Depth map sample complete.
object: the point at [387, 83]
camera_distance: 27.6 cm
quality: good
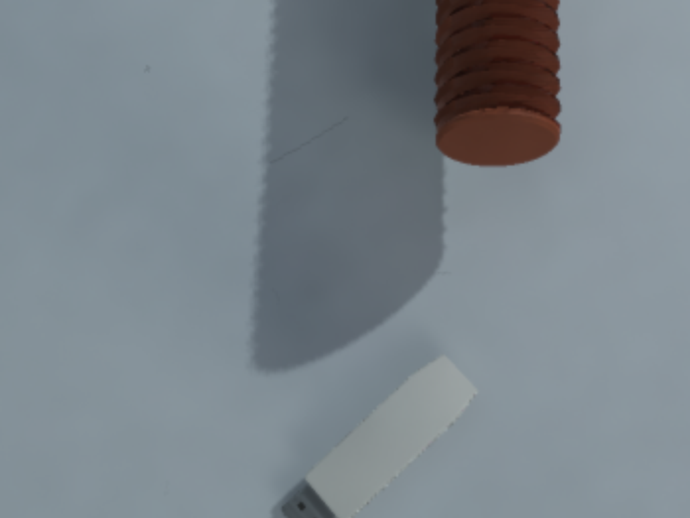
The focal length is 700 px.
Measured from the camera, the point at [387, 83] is 27.6 cm away.
